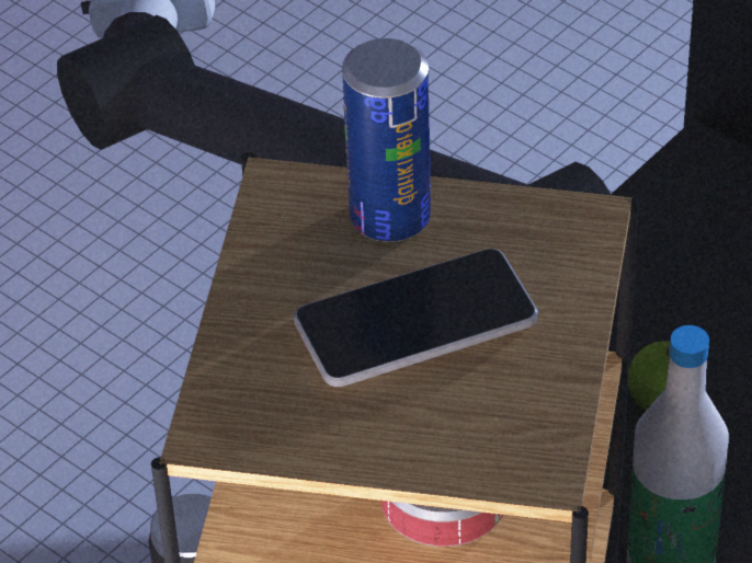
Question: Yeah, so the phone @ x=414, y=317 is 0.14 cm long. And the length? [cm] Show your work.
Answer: 0.14 cm can't be right, so I'll go by the picture.
Distance ~ 175.6 cm
Edge pixels: (309, 350), (521, 283)
Apparent size = sqrt((521 - 309)**2 + (350 - 283)**2) = 222 px
Focal length ~ 2800 px
Actual size = distance * apparent size / focal length = 175.6 * 222 / 2800 = 13.9 cm
